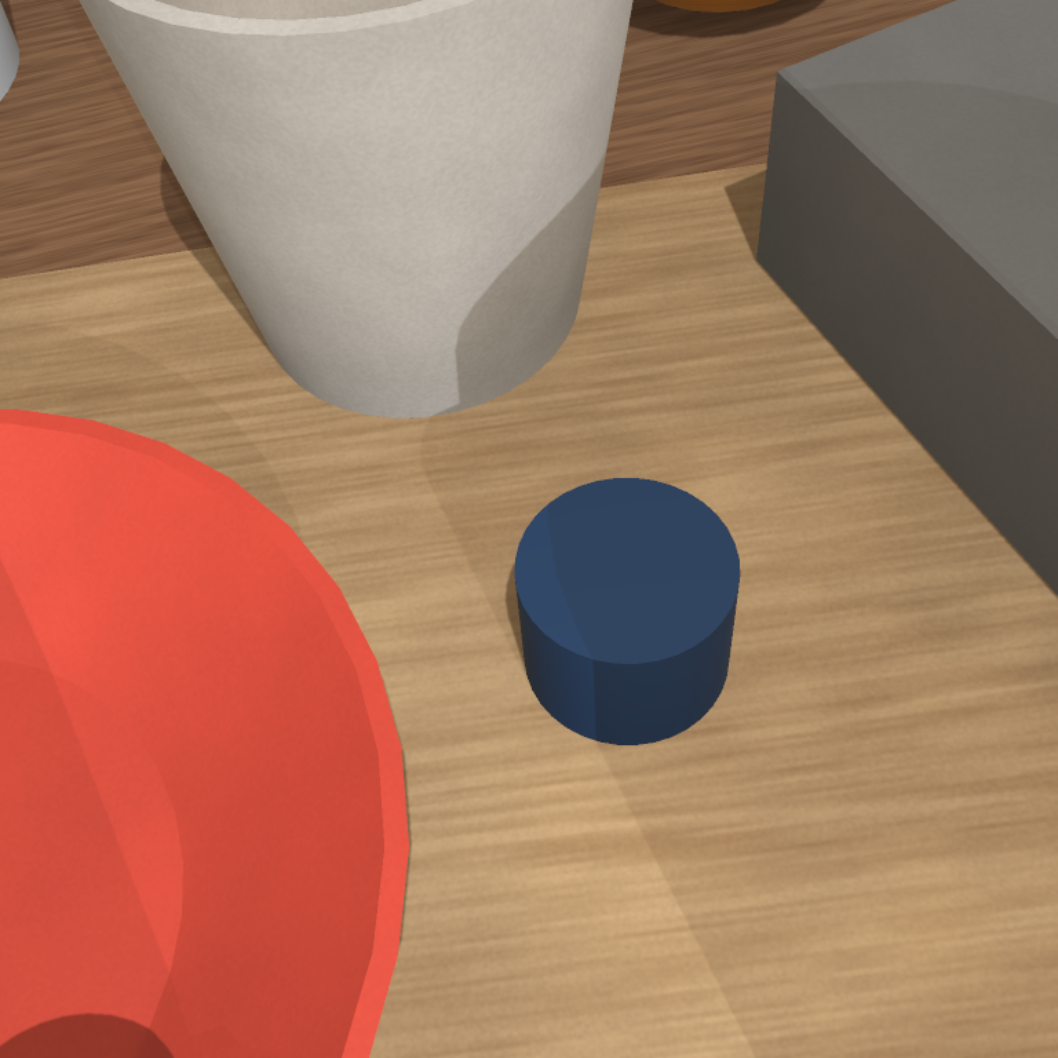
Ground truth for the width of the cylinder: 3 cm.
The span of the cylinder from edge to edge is 3 cm.
